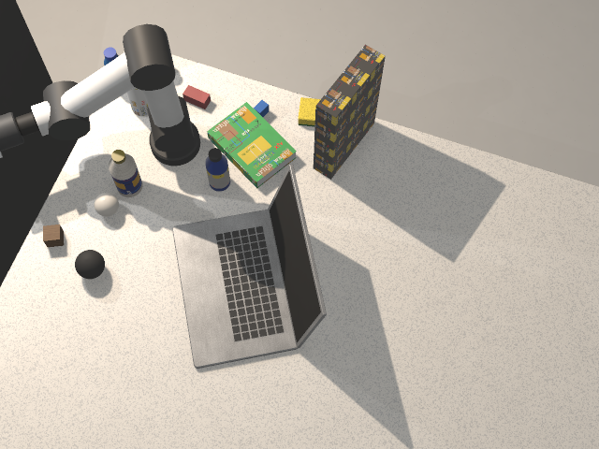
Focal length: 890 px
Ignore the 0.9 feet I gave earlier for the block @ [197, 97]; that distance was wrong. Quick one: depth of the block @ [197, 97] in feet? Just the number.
7.2
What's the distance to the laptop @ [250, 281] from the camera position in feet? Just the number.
6.6
